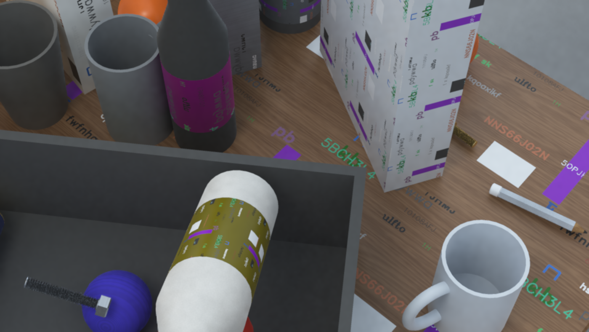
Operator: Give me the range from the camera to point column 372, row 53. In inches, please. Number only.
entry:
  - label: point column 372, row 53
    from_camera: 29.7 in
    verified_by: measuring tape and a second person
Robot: 29.7
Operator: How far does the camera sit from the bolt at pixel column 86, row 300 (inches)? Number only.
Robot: 27.5
